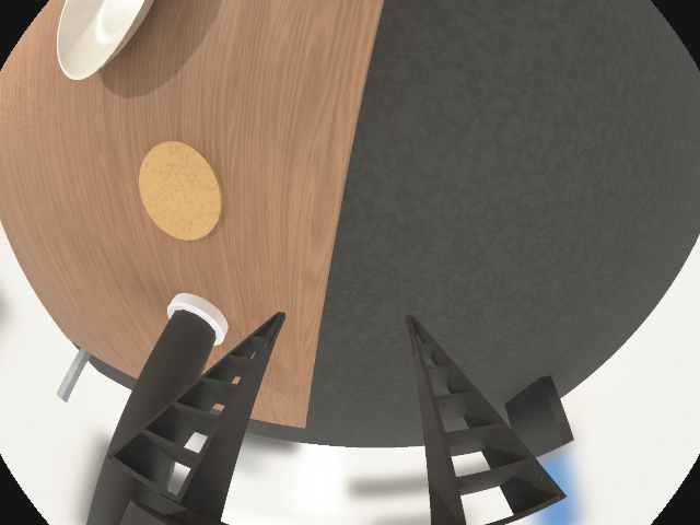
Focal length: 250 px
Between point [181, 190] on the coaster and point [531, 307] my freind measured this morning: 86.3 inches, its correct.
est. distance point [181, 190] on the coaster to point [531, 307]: 86.3 inches
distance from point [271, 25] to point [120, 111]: 8.3 inches
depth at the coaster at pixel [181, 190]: 9.2 inches
